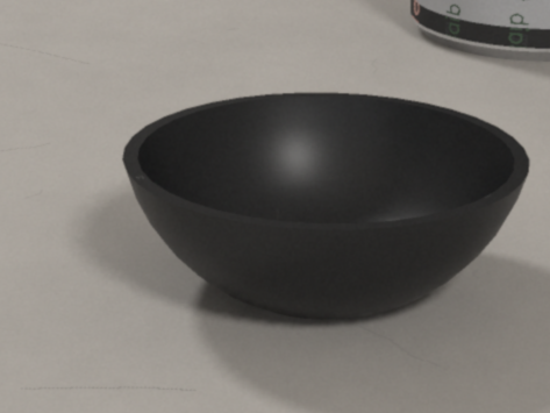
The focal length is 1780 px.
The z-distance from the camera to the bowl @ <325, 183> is 15.3 in.
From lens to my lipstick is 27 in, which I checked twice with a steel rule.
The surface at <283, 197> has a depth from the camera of 15.2 in.
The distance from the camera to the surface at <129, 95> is 19 in.
